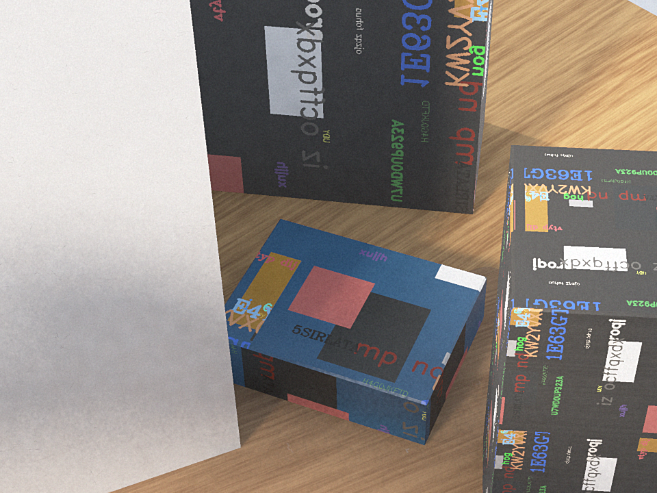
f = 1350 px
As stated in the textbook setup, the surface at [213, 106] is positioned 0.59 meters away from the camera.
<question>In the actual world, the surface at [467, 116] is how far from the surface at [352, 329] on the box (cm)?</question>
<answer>10.8 centimetres.</answer>
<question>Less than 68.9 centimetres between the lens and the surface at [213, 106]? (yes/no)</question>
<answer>Yes.</answer>
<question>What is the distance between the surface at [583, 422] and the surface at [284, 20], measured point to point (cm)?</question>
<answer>22.9 centimetres.</answer>
